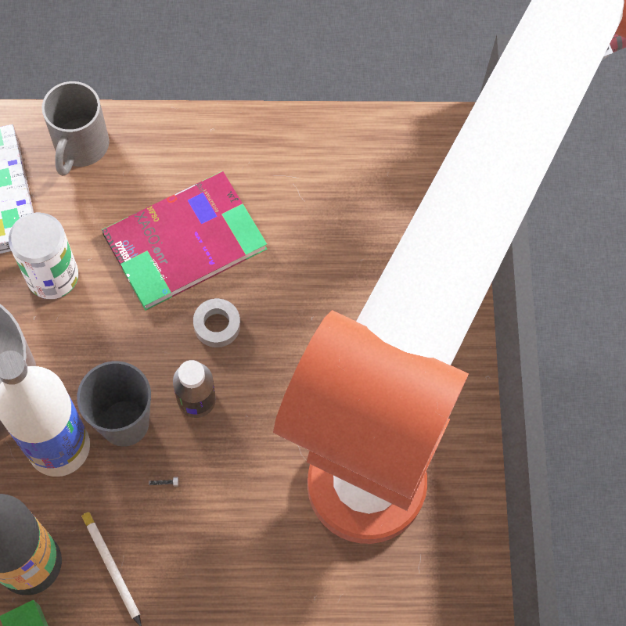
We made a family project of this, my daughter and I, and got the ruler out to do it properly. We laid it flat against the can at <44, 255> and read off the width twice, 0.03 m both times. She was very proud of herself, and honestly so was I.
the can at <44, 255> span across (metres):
0.03
